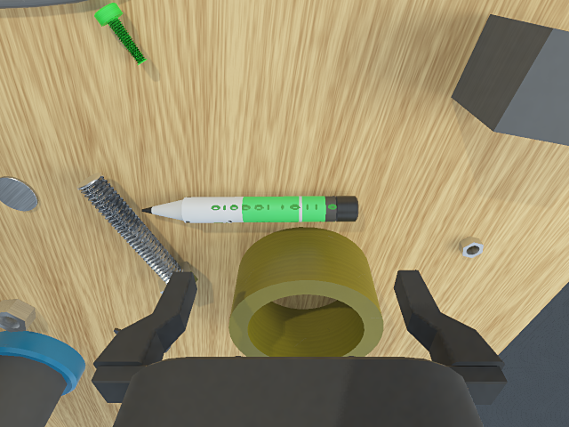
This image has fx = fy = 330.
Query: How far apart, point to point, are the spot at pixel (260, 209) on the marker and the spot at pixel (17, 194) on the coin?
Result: Around 15.7 cm
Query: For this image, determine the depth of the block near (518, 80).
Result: Around 12.7 cm
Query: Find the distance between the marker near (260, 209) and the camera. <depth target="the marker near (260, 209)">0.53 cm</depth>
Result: I think there's been a mix-up: it looks like 20 cm, not 0.53 cm.
